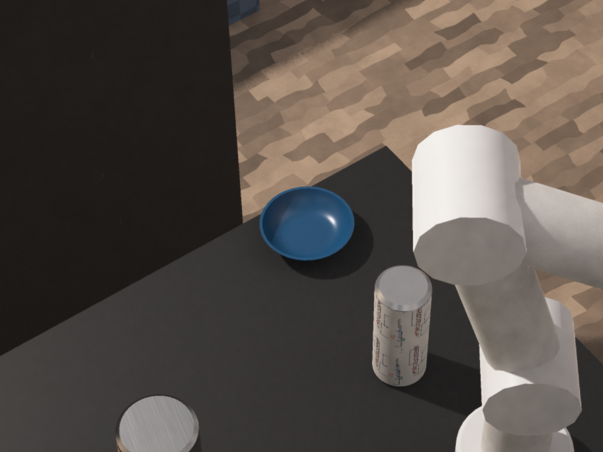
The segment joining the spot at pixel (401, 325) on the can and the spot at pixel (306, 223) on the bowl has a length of 0.25 m.
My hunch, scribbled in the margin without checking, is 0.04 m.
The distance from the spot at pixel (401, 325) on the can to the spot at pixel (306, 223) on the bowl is 0.25 m.
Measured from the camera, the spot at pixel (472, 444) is 1.48 m away.
